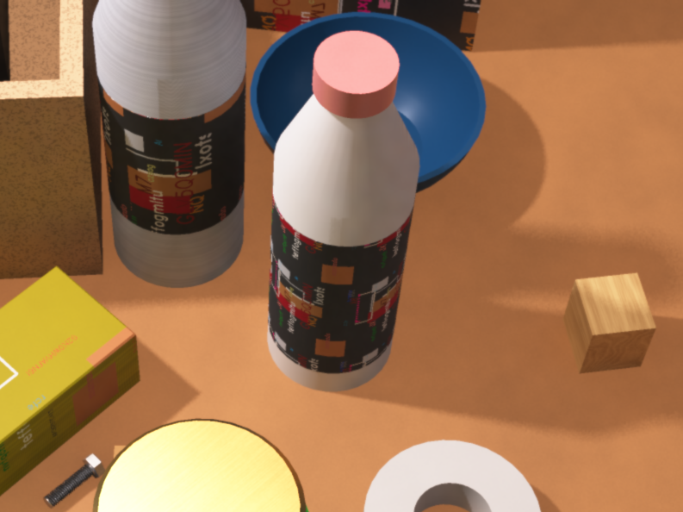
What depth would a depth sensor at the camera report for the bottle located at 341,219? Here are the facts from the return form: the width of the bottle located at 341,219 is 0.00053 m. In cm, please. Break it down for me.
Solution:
0.00053 m can't be right, so I'll go by the picture.
Actual size ~ 5.4 cm
Endpoints: (272, 208), (412, 214)
Size in pixels = sqrt((412 - 272)**2 + (214 - 208)**2) = 140 px
Focal length ~ 1560 px
Distance from the camera = focal length * actual size / size in pixels = 1560 * 5.4 / 140 = 60.2 cm
